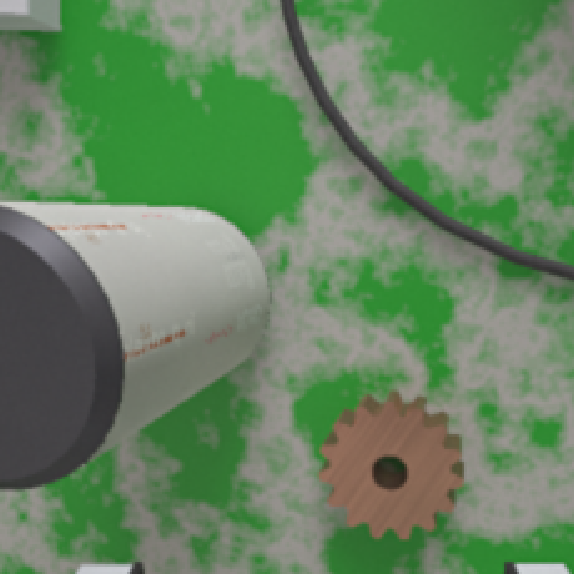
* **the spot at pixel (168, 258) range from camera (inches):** 7.3
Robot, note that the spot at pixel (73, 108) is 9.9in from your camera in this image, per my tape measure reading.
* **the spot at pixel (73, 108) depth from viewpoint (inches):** 9.9
